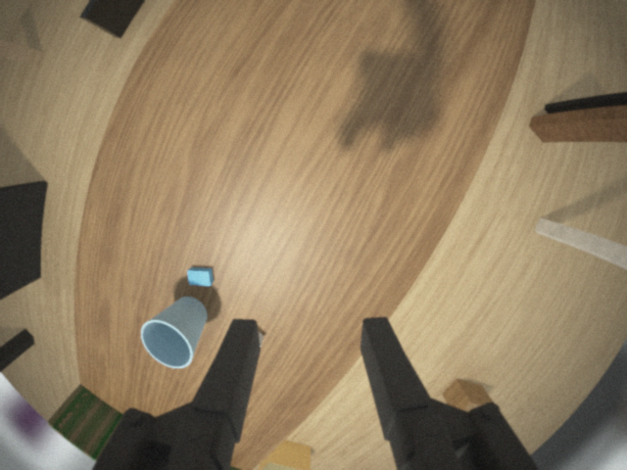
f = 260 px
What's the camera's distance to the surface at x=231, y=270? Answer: About 34.9 centimetres.
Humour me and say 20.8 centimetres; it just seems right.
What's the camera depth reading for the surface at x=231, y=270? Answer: About 34.9 centimetres.
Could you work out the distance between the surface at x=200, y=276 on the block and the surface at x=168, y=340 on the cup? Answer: About 11 centimetres.
